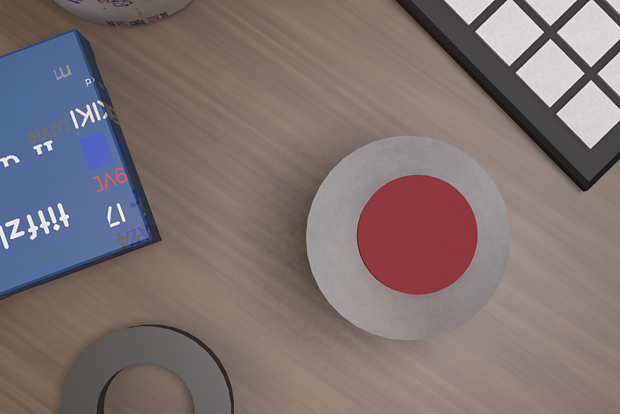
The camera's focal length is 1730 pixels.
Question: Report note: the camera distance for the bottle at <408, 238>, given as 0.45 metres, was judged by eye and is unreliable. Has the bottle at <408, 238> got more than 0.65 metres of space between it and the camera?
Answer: nope

